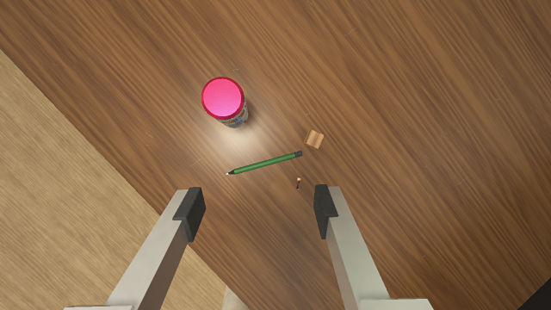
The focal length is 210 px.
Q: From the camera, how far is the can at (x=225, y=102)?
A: Around 25.4 centimetres.
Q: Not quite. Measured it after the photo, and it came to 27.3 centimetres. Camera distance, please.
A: It's 27.3 centimetres away.
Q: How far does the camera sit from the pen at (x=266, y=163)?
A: The camera is 41.5 centimetres from the pen at (x=266, y=163).
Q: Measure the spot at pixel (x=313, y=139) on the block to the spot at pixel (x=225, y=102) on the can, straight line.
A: Straight line: 19.7 centimetres.
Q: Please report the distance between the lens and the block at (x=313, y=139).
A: Depth: 40.6 centimetres.
